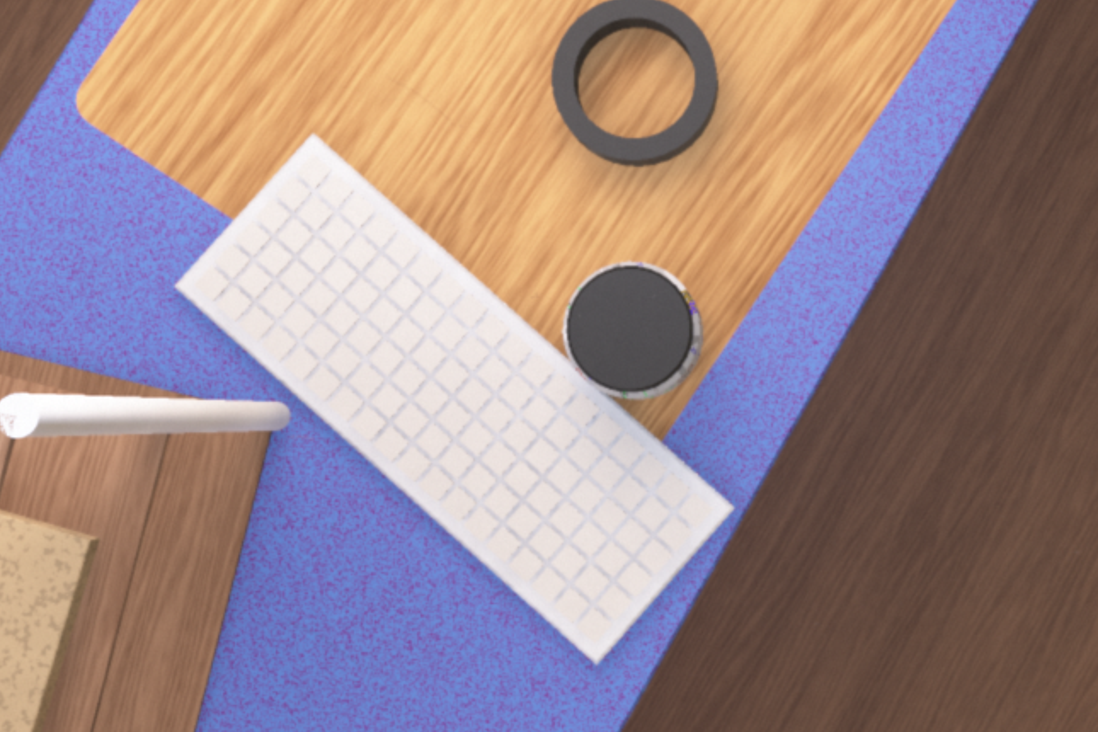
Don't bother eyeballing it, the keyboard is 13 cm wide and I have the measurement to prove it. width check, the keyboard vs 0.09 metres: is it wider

Yep.

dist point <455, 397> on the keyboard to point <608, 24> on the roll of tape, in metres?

0.26 metres.

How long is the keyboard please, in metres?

0.36 metres.

